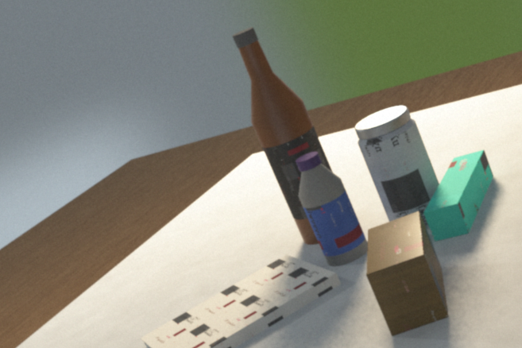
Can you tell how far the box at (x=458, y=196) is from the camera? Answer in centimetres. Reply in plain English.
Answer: Its depth is about 118.6 cm.
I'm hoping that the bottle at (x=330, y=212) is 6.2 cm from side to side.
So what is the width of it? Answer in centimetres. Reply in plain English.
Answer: Close to 5.7 cm.
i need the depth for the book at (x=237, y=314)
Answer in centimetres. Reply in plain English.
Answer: About 117.9 cm.
